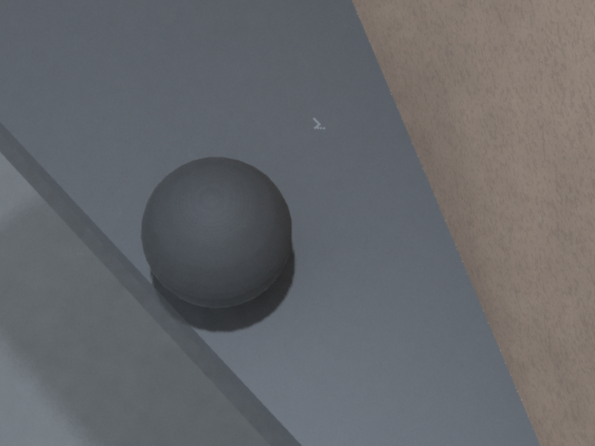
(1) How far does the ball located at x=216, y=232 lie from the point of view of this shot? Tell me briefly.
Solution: Looks like 276 mm.
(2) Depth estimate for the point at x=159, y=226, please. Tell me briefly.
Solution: Roughly 281 mm.
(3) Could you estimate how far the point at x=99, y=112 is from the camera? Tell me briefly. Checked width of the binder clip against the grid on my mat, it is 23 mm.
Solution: Roughly 335 mm.
